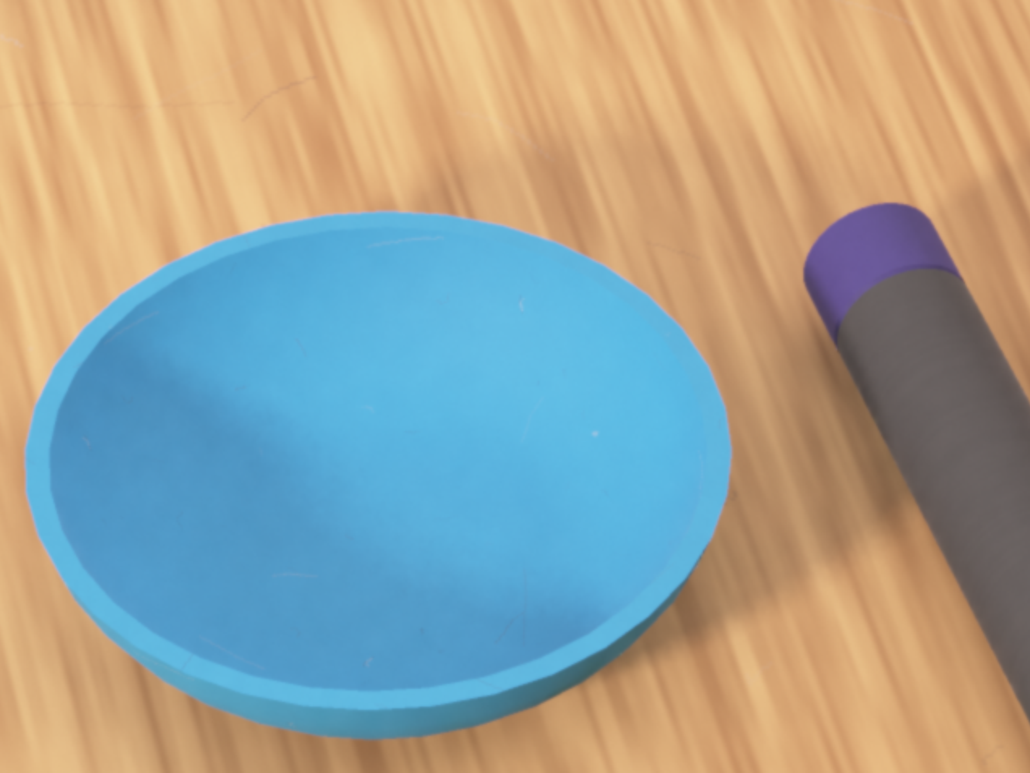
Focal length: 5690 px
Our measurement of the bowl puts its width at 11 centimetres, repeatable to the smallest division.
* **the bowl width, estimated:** 11 centimetres
